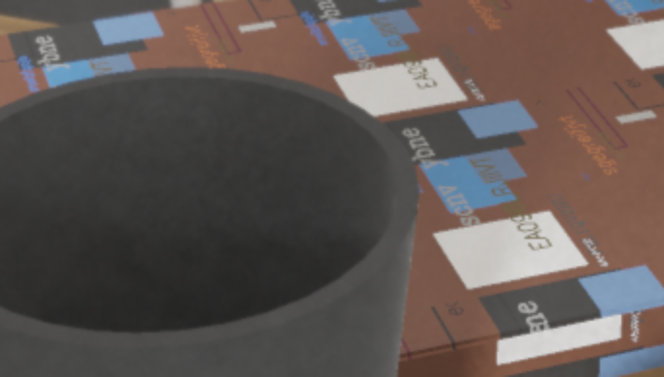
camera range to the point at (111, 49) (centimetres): 48.4
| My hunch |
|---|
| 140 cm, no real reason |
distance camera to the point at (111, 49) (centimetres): 48.4
